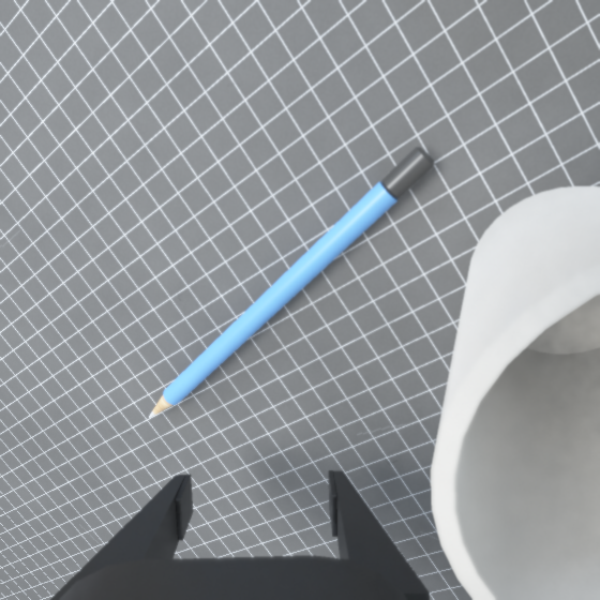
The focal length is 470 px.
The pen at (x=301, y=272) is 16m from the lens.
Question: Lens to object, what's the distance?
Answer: It looks closer to 0.149m, so I'd double-check that 16m.

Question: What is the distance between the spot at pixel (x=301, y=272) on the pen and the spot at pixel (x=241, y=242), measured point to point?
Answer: 0.025m

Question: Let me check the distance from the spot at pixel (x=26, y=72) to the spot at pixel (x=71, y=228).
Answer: 0.053m

